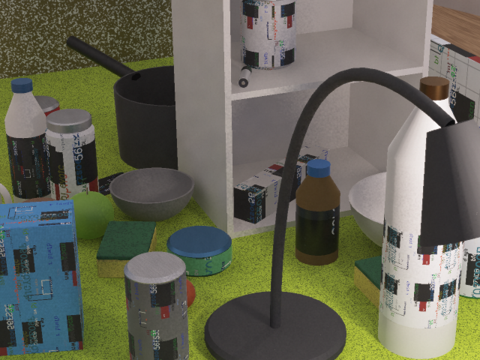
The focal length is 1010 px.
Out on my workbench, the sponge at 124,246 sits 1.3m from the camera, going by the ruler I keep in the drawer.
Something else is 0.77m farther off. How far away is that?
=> 2.07m
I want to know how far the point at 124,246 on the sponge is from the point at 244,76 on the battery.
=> Roughly 0.27m
